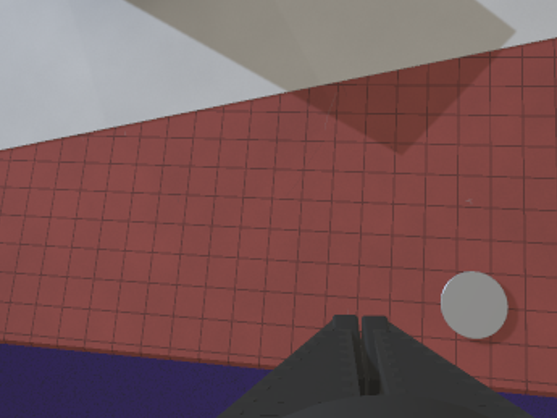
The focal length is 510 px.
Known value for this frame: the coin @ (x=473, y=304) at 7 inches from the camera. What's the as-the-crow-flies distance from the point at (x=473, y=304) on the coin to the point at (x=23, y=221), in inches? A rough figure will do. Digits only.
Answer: 7
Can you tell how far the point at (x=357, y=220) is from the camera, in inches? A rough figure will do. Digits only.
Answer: 8
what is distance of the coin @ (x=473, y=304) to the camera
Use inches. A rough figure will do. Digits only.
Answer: 7
